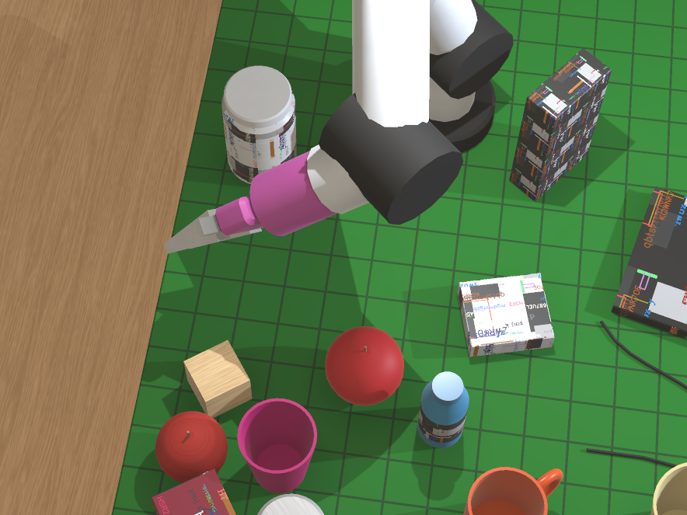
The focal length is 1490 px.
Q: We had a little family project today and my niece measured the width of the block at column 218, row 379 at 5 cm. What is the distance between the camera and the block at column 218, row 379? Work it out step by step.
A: True span ≈ 5.0 cm (from the question)
Endpoints: (193, 392), (243, 367)
Span in pixels = √((243 − 193)² + (392 − 367)²) = 56 px
Depth = focal length × true span / span in pixels = 1490 × 5.0 / 56 = 133.0 cm
